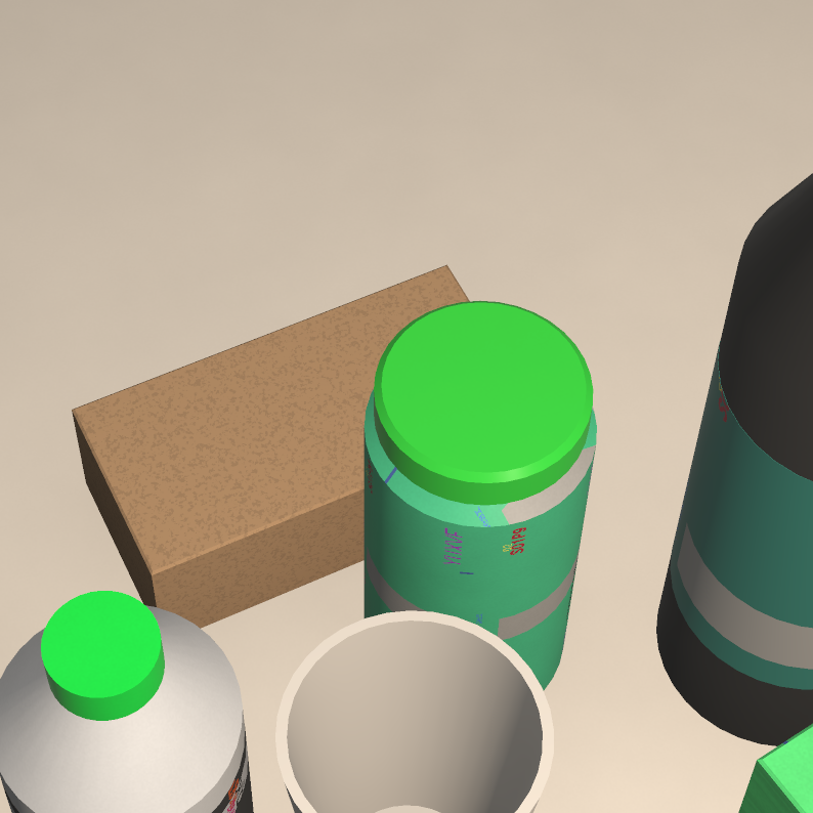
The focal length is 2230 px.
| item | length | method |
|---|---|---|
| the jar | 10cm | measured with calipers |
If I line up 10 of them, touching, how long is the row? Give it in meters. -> 1
